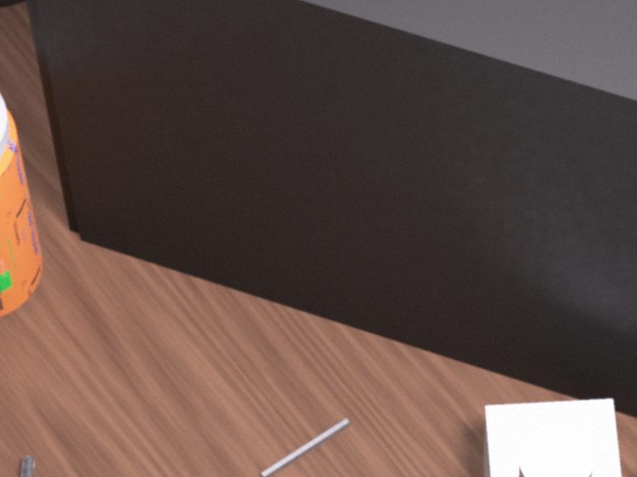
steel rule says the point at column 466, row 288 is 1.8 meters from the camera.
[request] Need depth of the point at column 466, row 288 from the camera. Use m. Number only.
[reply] 1.8
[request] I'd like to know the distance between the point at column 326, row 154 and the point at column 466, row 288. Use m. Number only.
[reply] 0.13
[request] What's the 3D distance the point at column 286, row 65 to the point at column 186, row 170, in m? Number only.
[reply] 0.16
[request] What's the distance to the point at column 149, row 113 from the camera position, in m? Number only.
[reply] 1.77
